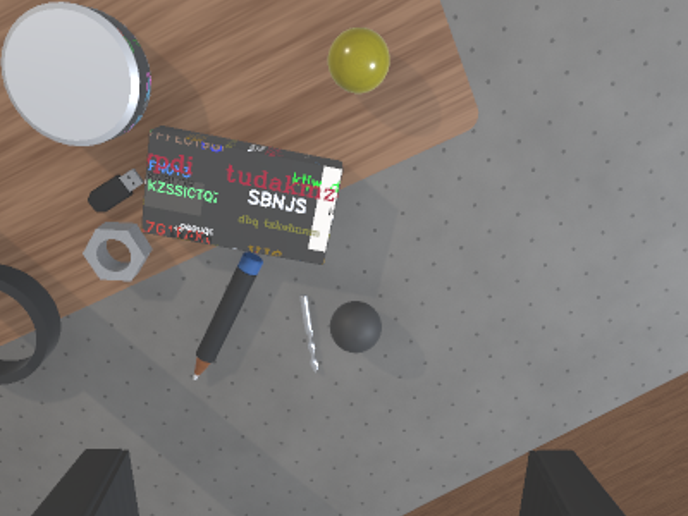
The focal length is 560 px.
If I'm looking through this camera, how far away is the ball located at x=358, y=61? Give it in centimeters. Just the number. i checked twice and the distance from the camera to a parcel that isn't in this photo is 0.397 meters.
34.7

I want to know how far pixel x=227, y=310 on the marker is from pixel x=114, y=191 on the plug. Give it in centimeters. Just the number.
11.8

